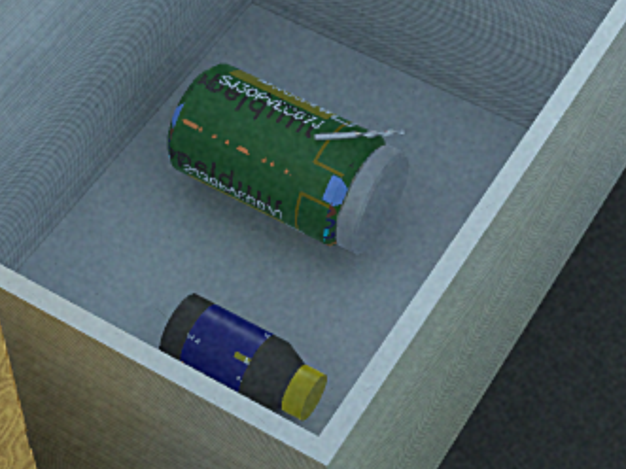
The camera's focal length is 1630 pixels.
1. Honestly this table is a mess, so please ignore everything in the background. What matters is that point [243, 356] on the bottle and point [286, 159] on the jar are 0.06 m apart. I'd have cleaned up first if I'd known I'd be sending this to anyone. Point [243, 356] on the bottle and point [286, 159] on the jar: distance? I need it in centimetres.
6 centimetres.
